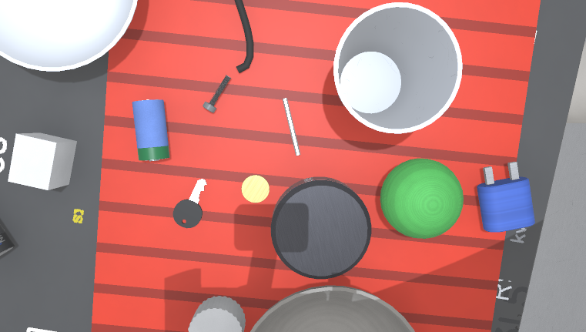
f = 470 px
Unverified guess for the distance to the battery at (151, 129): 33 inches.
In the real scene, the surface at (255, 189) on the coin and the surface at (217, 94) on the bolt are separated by 3.5 inches, point to point.
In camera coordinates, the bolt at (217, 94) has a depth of 16 inches.
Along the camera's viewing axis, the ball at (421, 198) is 14.1 inches out.
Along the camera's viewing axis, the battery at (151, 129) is 15.4 inches out.
